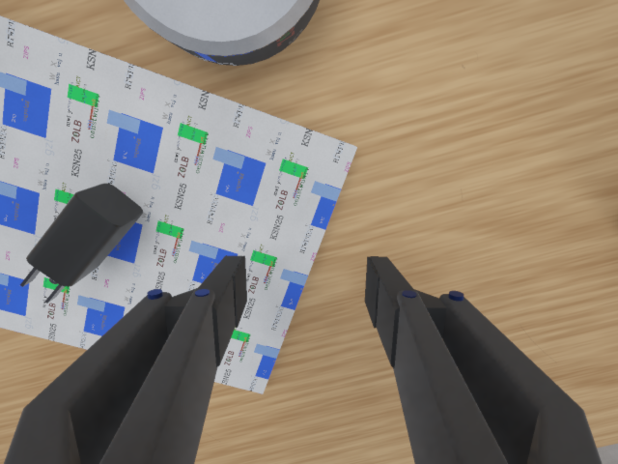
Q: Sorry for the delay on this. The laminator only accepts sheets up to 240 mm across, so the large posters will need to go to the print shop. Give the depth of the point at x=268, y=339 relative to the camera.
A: 199 mm.
